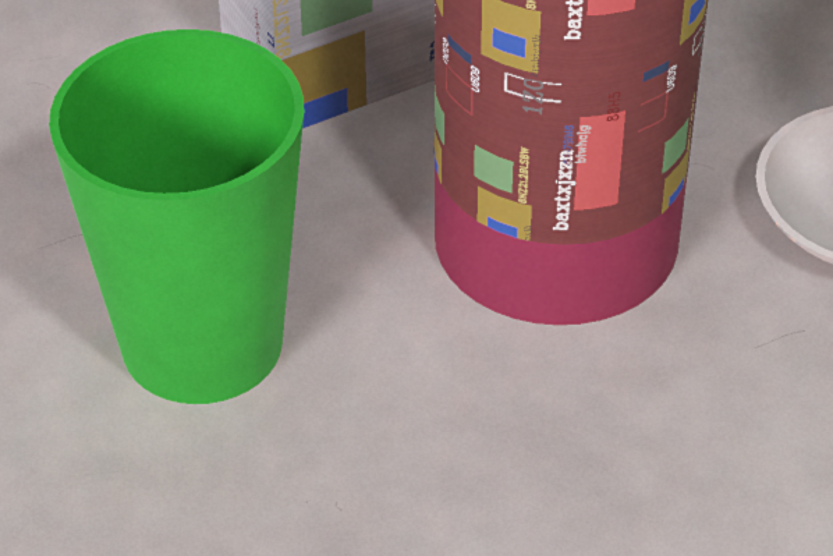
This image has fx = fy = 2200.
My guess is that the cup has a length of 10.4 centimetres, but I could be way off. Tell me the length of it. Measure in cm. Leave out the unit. 12.4
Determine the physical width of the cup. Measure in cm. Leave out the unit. 7.1
